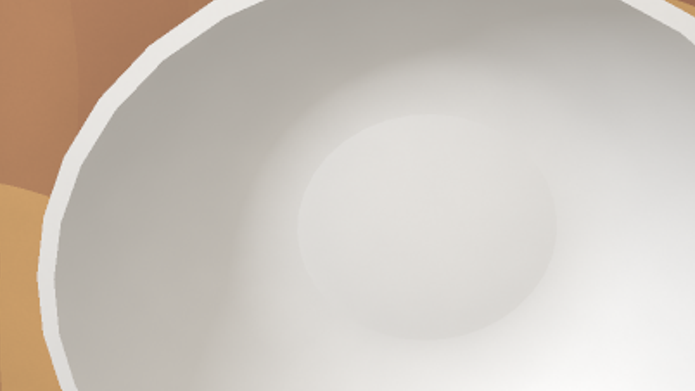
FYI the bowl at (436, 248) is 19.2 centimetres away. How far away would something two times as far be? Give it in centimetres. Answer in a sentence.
That comes to 38.4 centimetres.
